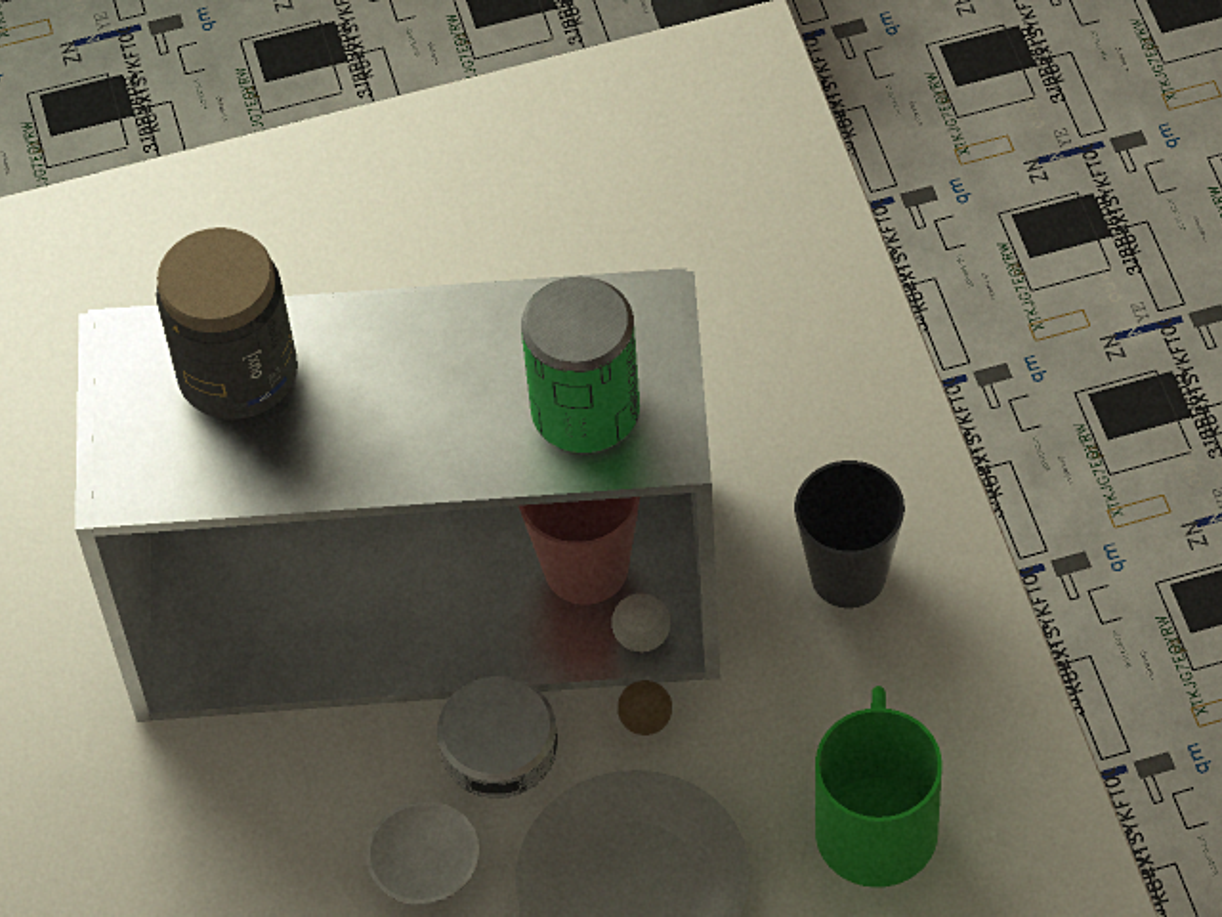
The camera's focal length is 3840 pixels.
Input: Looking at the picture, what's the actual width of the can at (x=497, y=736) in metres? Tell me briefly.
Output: Looks like 0.08 m.
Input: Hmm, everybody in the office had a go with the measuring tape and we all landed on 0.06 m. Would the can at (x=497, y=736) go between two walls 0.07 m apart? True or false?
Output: True.
